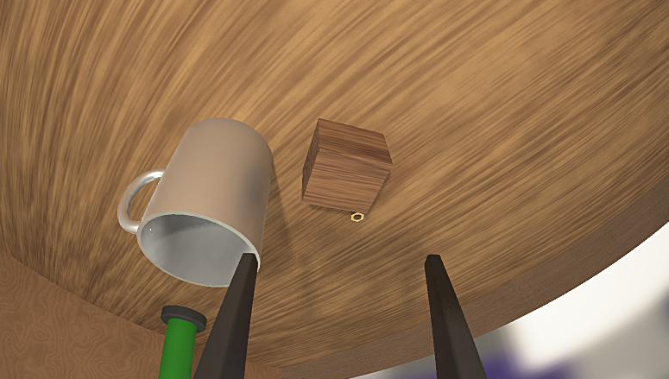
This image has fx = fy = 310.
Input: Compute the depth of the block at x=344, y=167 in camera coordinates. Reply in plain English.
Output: Along the camera's viewing axis, the block at x=344, y=167 is 8.7 inches out.
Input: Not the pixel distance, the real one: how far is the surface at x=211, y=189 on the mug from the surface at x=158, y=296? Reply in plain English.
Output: The distance from the surface at x=211, y=189 on the mug to the surface at x=158, y=296 is 15.8 inches.
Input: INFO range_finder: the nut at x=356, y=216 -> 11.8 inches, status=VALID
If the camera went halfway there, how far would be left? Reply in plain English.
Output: Going by the figure you gave, it's 5.9 inches.
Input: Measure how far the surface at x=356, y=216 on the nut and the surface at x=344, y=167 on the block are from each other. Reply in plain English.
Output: The distance from the surface at x=356, y=216 on the nut to the surface at x=344, y=167 on the block is 4.1 inches.
